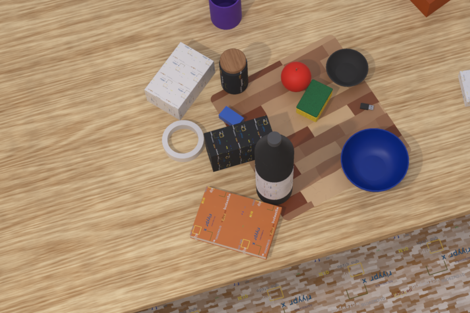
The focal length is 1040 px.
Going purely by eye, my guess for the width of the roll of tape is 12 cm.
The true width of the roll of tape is 10 cm.
